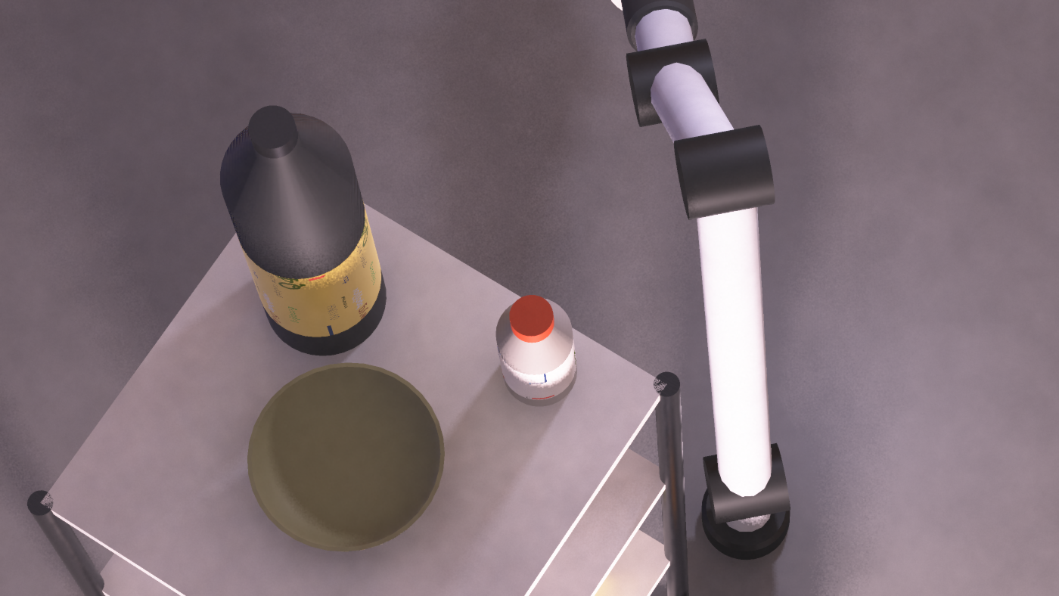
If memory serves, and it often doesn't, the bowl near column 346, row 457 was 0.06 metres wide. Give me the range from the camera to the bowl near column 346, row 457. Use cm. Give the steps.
Real size ≈ 13.6 cm
Edge pixels: (276, 526), (415, 387)
Apparent size = √((415 - 276)² + (526 - 387)²) = 197 px
Focal length ≈ 3470 px
Distance = focal length · real size / apparent size = 3470 · 13.6 / 197 = 239.6 cm
